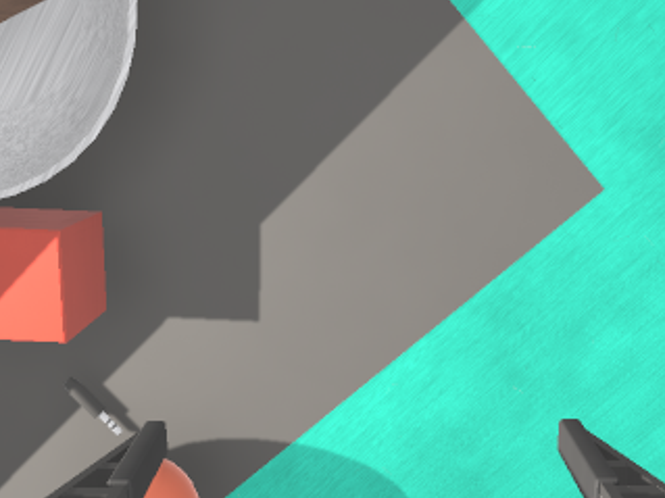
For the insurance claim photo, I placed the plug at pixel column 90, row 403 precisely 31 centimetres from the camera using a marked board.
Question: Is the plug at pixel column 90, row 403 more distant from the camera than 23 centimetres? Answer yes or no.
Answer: yes

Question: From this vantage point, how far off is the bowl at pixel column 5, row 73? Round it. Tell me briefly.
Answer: The depth is 27 centimetres.

